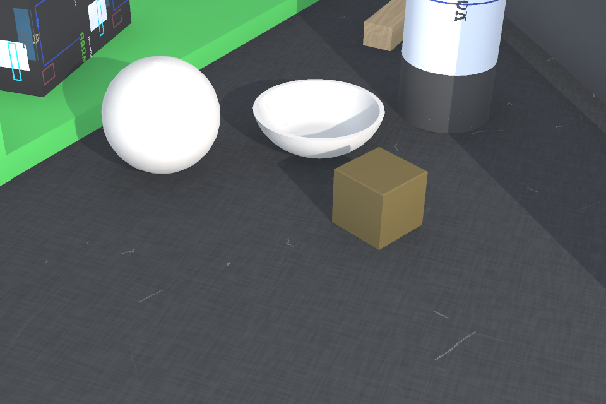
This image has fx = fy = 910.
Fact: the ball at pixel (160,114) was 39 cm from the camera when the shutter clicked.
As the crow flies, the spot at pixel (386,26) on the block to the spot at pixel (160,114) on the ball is 19.6 cm.
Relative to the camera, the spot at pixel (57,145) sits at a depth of 43.9 cm.
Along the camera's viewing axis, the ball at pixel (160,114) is 39 cm out.
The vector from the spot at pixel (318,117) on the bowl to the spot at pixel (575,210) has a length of 13.6 cm.
